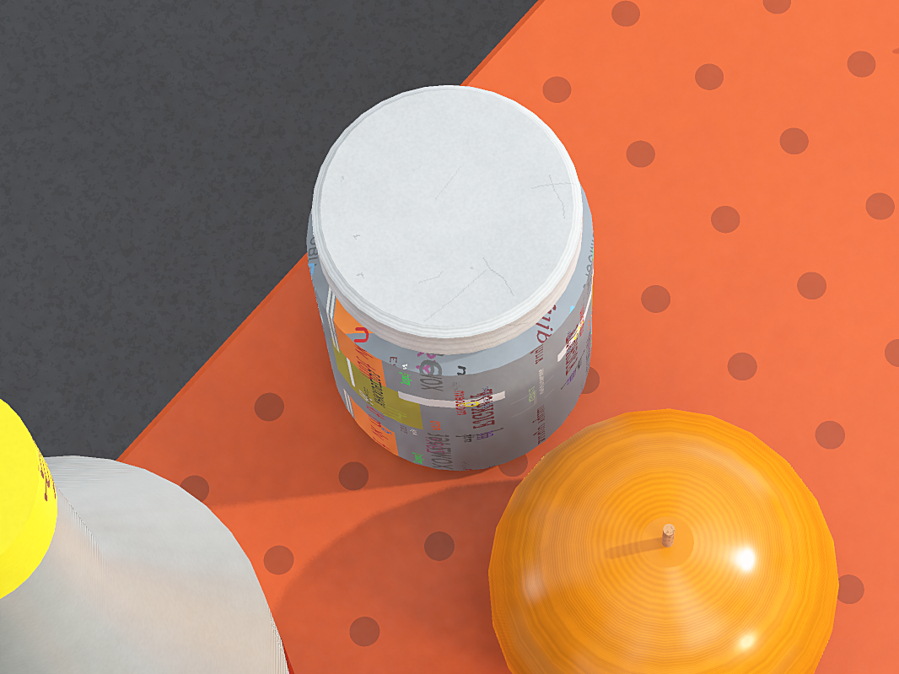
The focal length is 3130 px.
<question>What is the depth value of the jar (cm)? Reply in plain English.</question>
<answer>66.7 cm or so.</answer>
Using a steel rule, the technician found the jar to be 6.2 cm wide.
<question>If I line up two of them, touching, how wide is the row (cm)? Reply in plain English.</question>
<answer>It works out to 12.4 cm.</answer>
